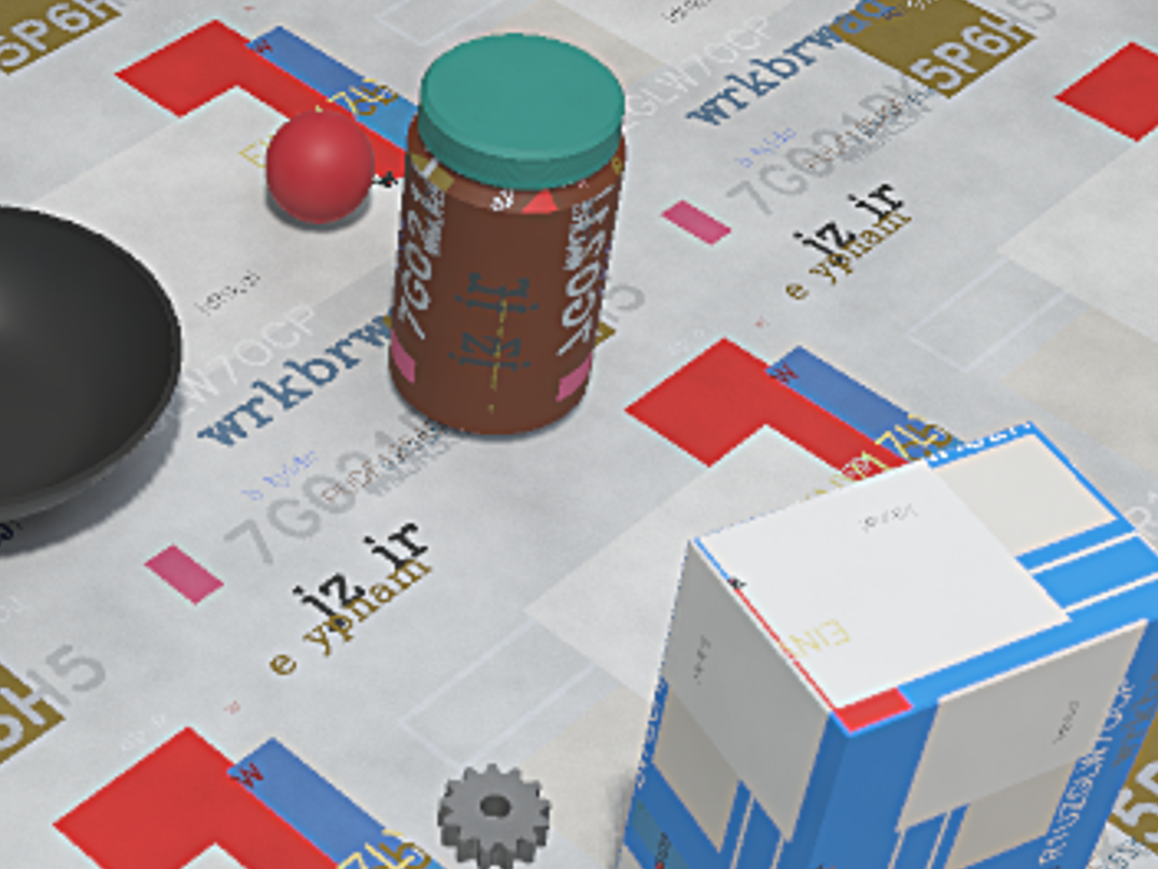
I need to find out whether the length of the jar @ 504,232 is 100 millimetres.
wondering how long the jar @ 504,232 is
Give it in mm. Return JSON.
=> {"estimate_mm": 128}
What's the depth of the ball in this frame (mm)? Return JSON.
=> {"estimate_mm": 890}
